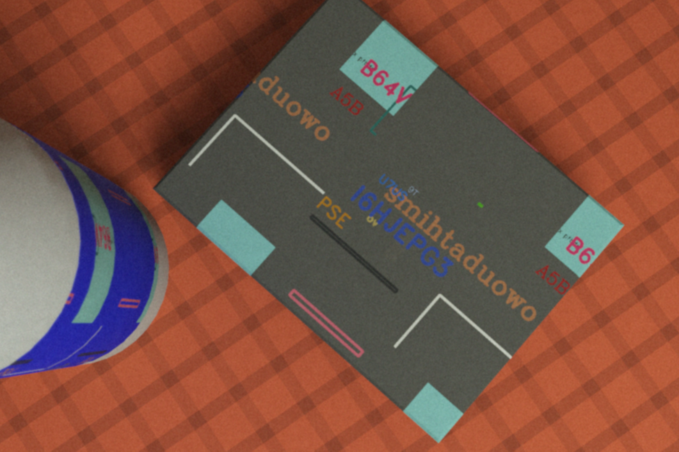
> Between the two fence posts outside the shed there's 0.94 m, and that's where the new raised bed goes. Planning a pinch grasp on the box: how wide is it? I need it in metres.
0.093
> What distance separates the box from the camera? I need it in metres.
0.252
